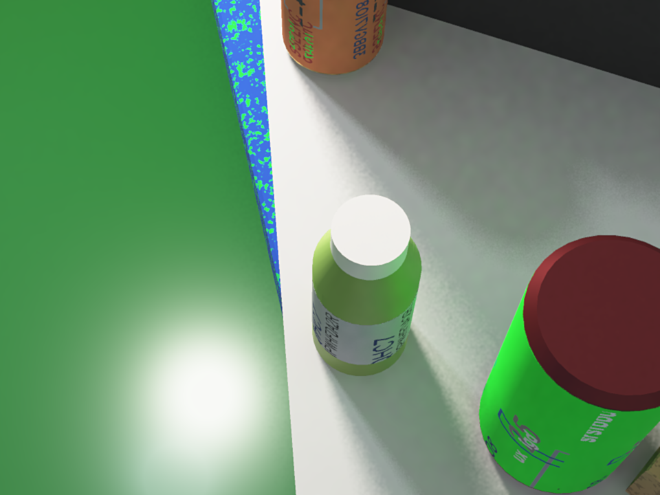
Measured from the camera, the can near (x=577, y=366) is 375 millimetres away.
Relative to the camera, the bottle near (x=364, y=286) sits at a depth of 428 millimetres.
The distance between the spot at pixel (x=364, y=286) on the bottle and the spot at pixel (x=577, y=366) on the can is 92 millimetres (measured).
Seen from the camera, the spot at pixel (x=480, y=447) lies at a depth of 490 millimetres.
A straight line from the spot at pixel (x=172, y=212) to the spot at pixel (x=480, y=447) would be 1017 millimetres long.
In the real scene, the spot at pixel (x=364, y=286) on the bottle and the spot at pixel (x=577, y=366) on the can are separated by 92 millimetres, point to point.
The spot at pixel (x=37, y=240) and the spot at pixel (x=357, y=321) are 1067 millimetres apart.
